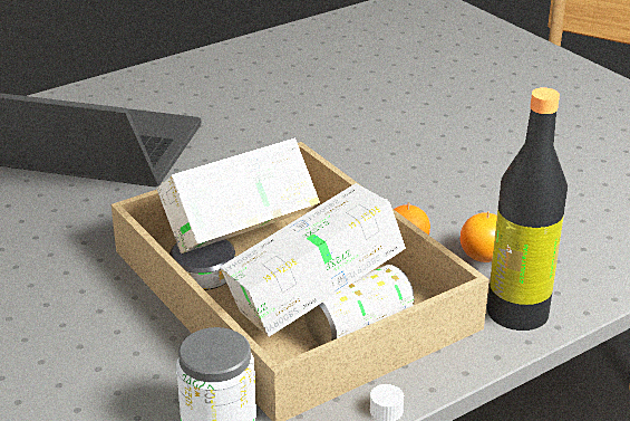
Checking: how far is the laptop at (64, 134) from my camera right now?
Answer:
Approx. 1.57 m.
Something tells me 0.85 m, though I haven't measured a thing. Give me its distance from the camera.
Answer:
Approx. 1.57 m.
